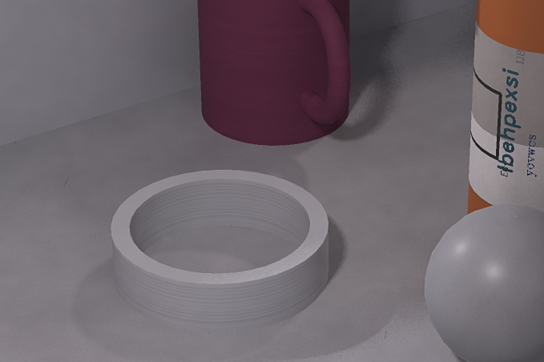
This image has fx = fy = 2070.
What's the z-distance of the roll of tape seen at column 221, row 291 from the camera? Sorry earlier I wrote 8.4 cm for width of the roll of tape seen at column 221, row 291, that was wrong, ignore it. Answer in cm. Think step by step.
Real size ≈ 8.9 cm
Edge pixels: (112, 251), (328, 251)
Size in pixels = 328 − 112 = 216 px
Distance from the camera = focal length × real size / size in pixels = 2070 × 8.9 / 216 = 85.3 cm
